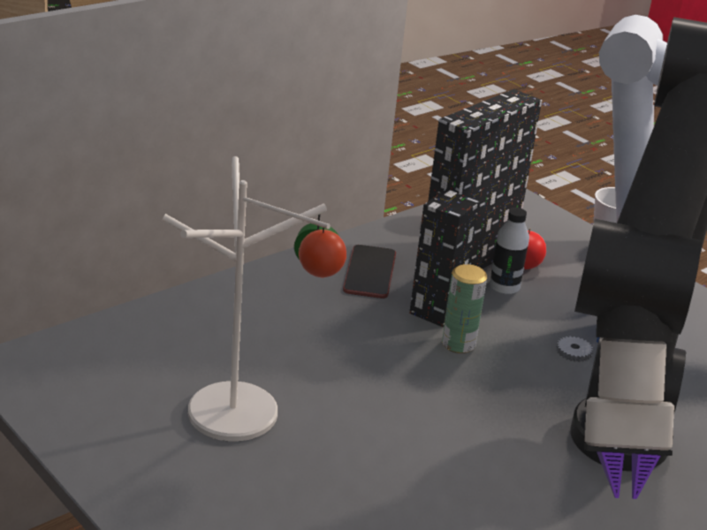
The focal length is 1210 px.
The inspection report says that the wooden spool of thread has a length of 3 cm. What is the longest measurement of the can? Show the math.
Distance ≈ 184.7 cm
Edge pixels: (457, 353), (471, 265)
Size in the image = √((471 − 457)² + (353 − 265)²) = 89 px
Actual size = distance × size in the image ÷ focal length = 184.7 × 89 ÷ 1210 = 13.6 cm
